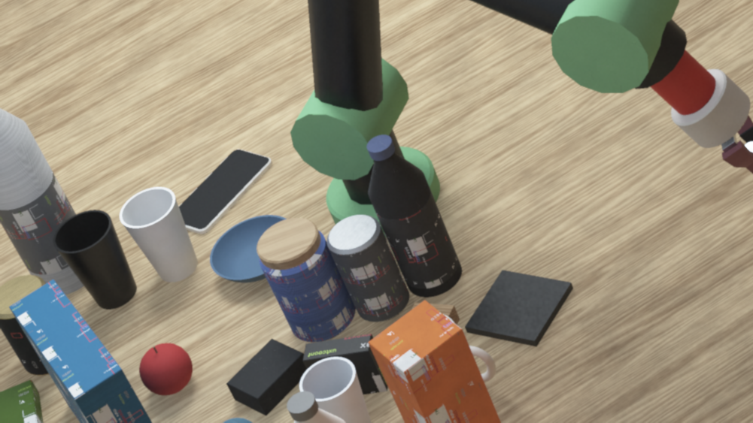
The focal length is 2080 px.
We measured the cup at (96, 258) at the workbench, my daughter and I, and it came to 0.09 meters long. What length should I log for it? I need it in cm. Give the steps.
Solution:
True size = 9.0 cm (your figure)
No estimate is needed, so the answer is 9.0 cm.
